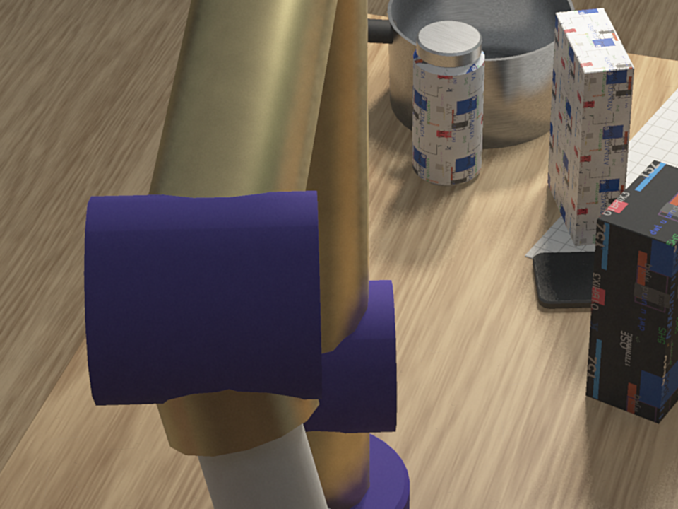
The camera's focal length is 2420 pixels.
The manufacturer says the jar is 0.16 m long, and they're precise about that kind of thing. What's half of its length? 0.08 m.
